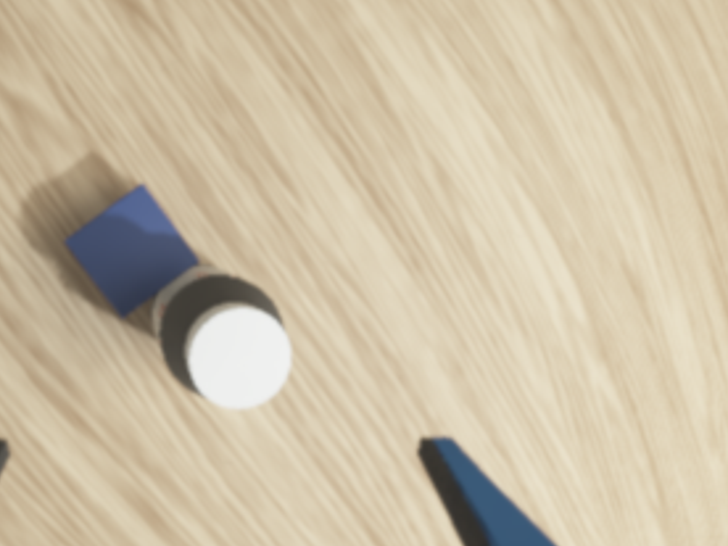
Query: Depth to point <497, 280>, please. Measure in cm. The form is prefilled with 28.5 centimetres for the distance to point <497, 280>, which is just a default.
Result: 33 centimetres
